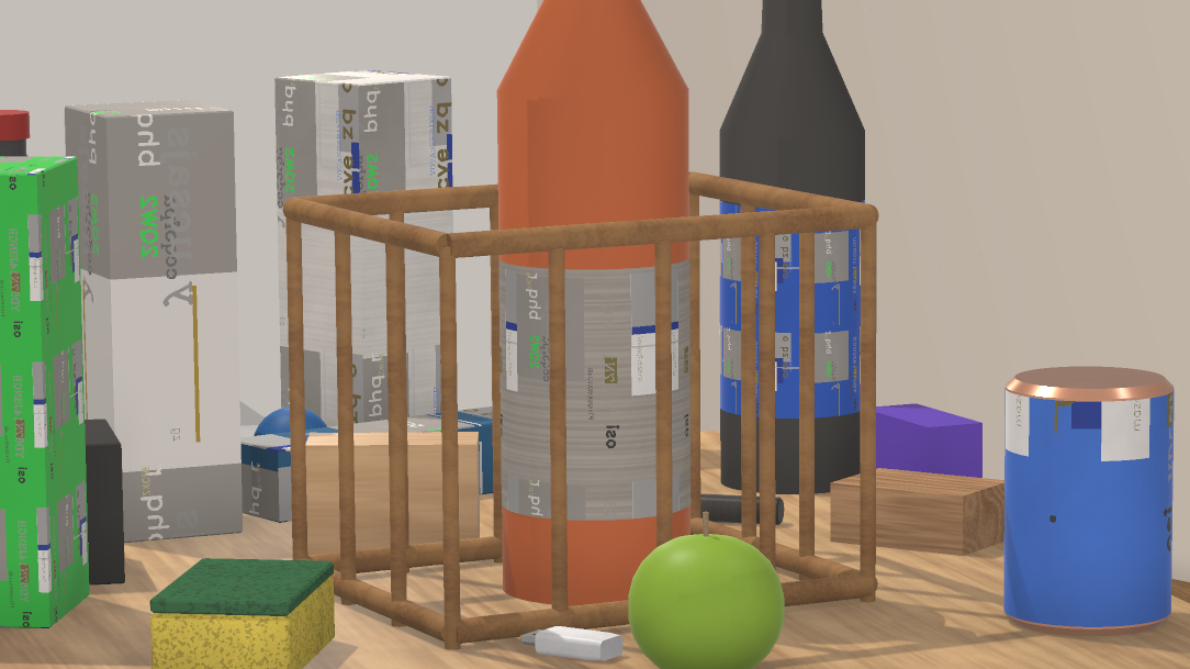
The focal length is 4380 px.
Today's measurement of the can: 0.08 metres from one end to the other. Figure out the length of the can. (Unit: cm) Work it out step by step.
True span ≈ 8.0 cm (given)
There's nothing to calculate: the length is 8.0 cm.
